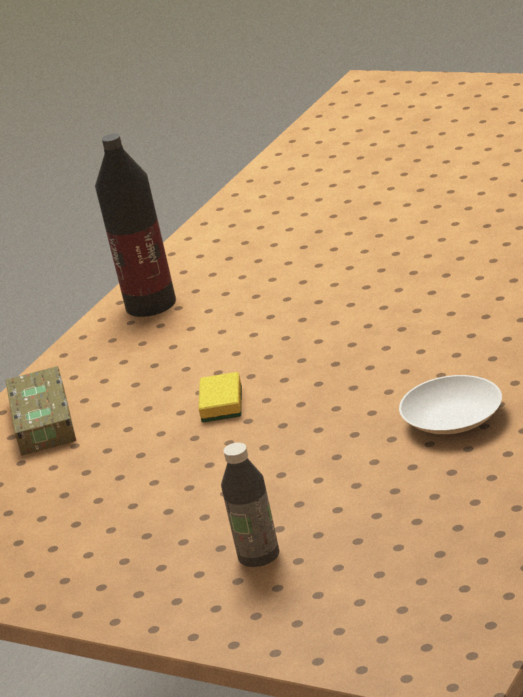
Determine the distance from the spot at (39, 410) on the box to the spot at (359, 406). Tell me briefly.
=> ~1.6 ft
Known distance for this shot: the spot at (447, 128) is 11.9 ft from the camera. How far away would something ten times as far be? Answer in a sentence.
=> That would be 119 ft.
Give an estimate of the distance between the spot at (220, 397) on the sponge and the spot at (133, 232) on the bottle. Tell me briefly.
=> 1.3 ft
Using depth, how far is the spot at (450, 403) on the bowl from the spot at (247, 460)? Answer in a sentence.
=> I get 1.4 ft.
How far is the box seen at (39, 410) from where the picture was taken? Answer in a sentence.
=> The camera is 9.4 ft from the box seen at (39, 410).
